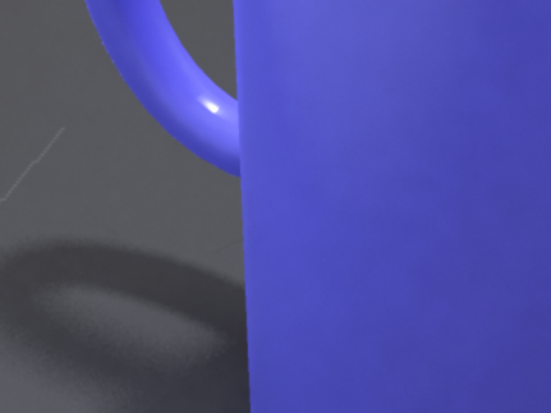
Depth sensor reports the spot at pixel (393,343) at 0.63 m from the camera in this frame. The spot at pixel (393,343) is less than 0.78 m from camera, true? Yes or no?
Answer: Yes.
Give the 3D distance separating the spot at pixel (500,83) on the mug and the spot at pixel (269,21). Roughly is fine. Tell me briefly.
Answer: Straight line: 0.04 m.
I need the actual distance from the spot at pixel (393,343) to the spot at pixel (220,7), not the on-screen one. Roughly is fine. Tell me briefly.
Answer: Straight line: 0.17 m.
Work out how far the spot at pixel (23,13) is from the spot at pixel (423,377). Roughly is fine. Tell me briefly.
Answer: Straight line: 0.19 m.
